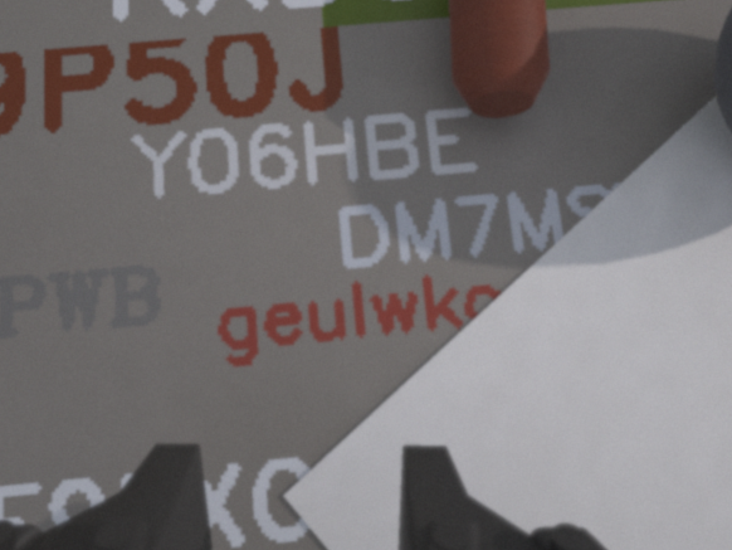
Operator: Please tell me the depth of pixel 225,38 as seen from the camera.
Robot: Roughly 15.2 centimetres.
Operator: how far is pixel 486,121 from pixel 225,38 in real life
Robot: My estimate is 6.8 centimetres.
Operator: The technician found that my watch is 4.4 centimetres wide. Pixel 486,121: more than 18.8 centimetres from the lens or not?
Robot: no
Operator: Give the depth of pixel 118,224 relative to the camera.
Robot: That's 14.4 centimetres.
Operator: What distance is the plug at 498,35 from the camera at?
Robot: Depth: 12.9 centimetres.
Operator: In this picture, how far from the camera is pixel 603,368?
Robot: Around 13.8 centimetres.
